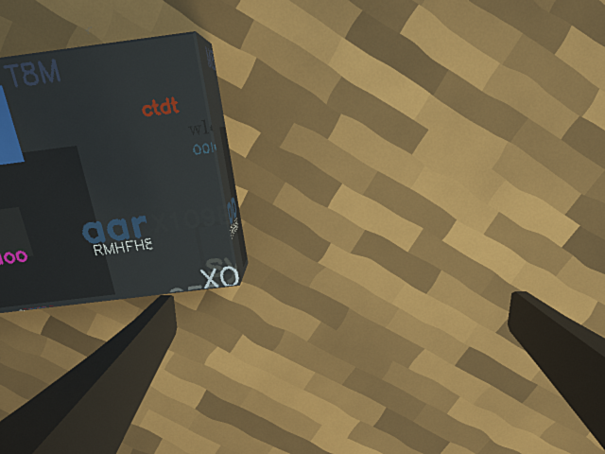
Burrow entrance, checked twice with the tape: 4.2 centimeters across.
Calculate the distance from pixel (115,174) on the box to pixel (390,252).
10.9 centimeters
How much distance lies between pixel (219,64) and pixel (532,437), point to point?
21.8 centimeters
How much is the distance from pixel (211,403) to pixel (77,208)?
10.7 centimeters
